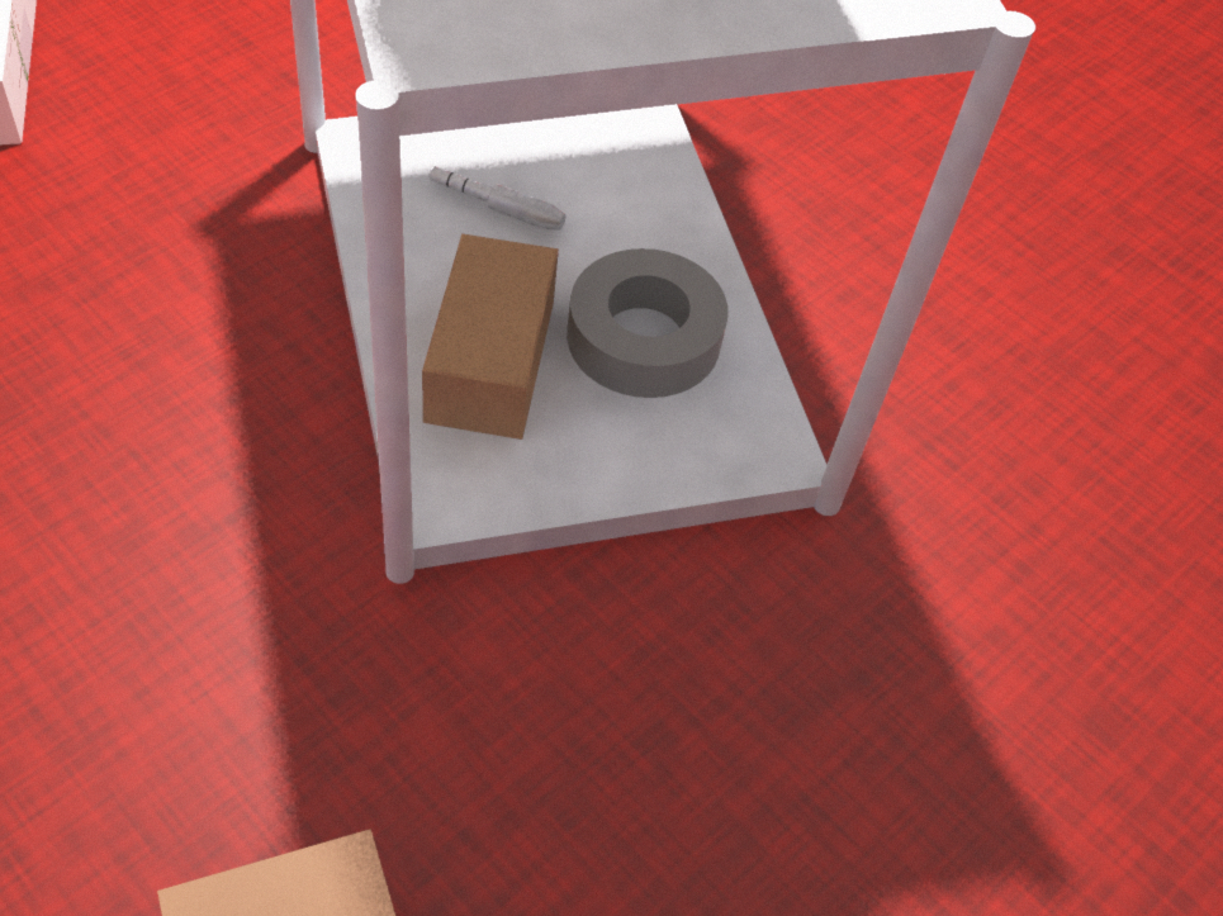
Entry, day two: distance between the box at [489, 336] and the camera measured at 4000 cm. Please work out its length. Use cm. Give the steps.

4000 cm can't be right, so I'll go by the picture.
Distance from the camera: about 53.8 cm
Edges: (466, 430), (509, 241)
Size in pixels = sqrt((509 - 466)^2 + (430 - 241)^2) = 194 px
Focal length: about 1420 px
Actual size = distance from the camera * size in pixels / focal length = 53.8 * 194 / 1420 = 7.4 cm
